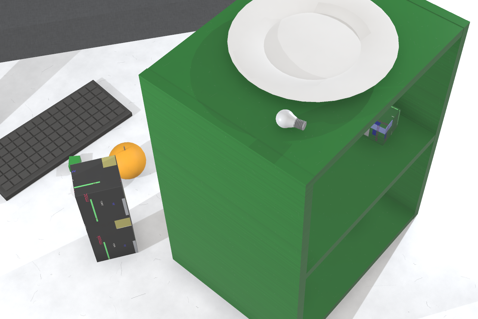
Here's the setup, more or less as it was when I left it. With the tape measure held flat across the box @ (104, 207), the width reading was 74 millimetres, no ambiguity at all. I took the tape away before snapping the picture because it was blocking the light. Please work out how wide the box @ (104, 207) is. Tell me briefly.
Width-wise, the box @ (104, 207) comes in at 74 millimetres.
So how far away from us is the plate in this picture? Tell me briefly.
The camera sees the plate at a depth of 1006 millimetres.
